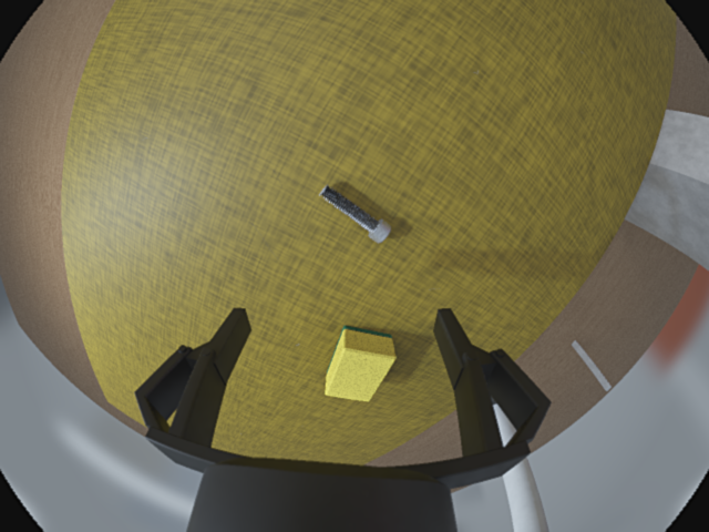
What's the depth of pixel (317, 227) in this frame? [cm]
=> 22
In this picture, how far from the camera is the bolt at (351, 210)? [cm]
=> 19.9
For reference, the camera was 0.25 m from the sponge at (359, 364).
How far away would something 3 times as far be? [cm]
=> 75
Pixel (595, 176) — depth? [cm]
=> 19.2
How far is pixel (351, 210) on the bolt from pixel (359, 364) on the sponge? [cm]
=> 15.5
